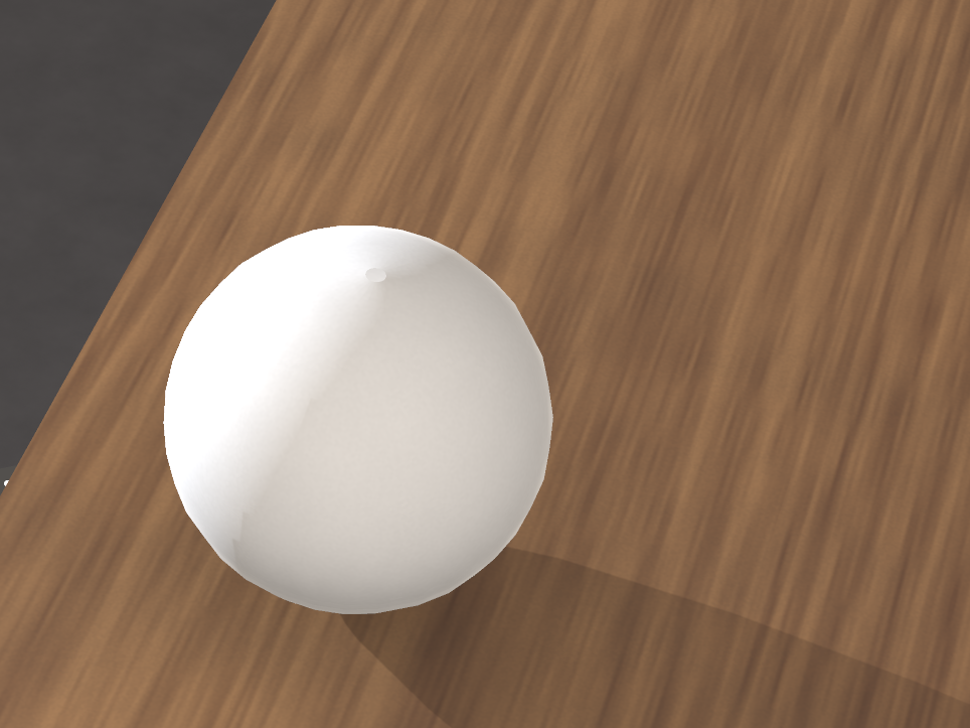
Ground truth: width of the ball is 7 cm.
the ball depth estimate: 57 cm
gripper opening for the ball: 7 cm
